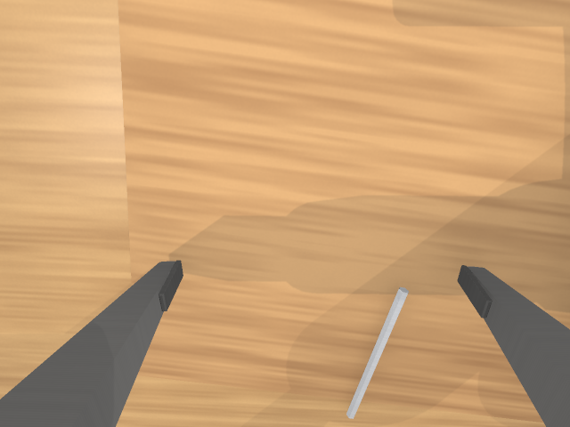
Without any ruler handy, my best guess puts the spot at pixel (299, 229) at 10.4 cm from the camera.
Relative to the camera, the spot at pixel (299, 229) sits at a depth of 12.6 cm.
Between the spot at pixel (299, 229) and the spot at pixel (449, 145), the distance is 5.7 cm.
